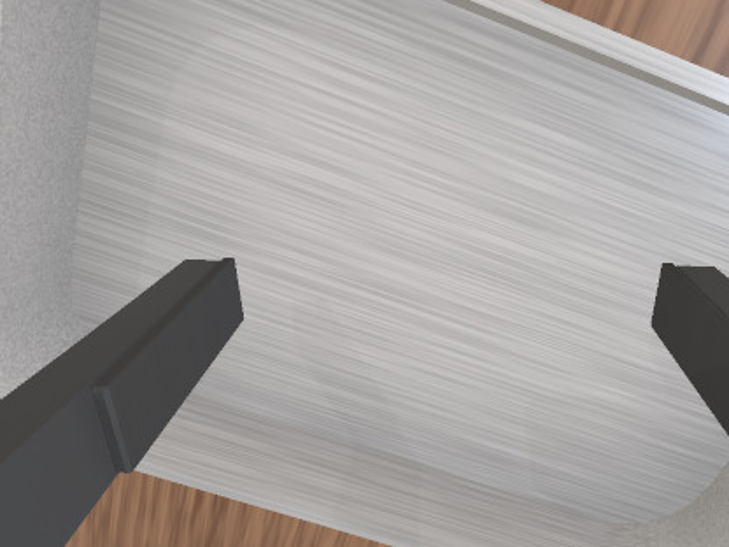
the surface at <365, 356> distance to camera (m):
0.135
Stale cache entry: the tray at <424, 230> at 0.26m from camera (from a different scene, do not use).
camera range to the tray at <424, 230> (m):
0.117
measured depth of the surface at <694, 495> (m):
0.138
